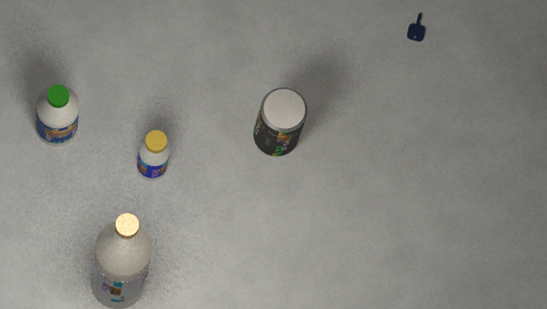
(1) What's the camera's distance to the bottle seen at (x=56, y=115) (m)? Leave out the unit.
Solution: 3.52
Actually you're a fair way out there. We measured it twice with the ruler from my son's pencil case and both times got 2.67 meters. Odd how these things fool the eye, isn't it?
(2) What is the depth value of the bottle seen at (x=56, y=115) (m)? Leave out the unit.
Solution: 2.67
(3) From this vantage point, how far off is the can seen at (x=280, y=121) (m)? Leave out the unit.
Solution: 2.69
